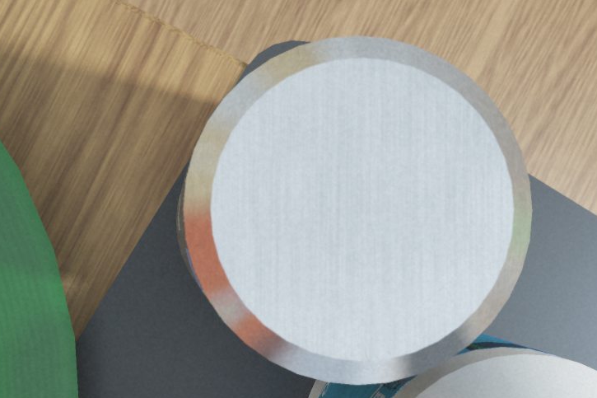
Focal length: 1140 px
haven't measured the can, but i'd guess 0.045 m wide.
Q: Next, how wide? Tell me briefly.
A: For the can, the width is 0.052 m.
